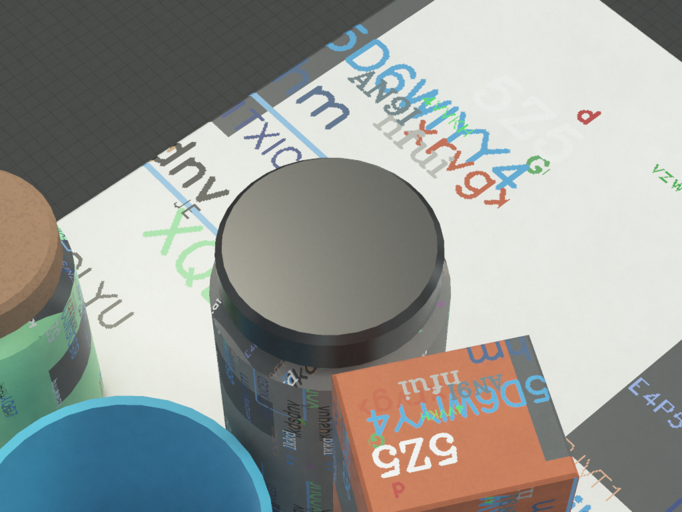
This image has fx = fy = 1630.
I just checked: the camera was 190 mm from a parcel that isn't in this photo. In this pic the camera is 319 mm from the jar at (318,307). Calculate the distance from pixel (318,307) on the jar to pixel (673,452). It comes to 146 mm.
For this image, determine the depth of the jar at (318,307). 319 mm from the camera.
